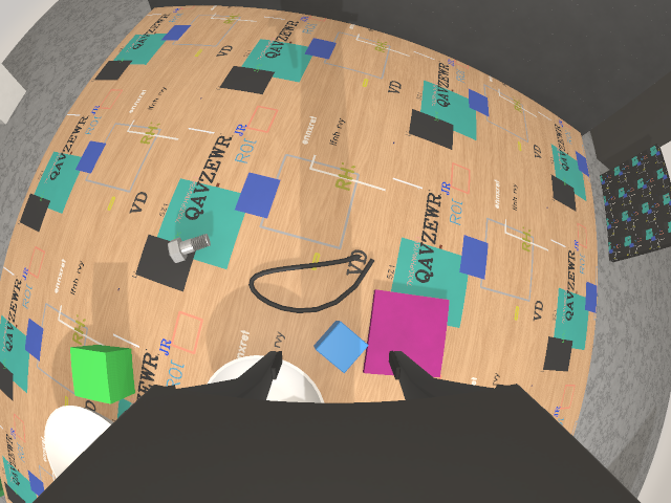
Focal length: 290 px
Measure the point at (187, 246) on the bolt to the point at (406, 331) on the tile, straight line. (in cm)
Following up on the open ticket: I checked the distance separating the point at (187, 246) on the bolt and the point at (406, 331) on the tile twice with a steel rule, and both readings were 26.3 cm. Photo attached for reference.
26.3 cm

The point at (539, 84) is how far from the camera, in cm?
41.5 cm

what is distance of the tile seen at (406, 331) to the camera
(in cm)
31.6 cm

